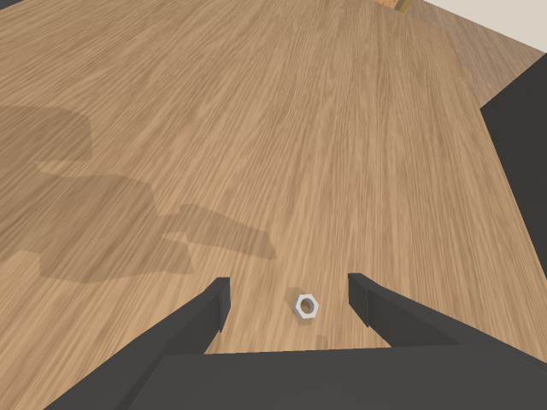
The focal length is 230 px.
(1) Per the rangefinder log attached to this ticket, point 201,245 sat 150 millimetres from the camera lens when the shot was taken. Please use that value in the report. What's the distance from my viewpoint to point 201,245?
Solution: 150 millimetres
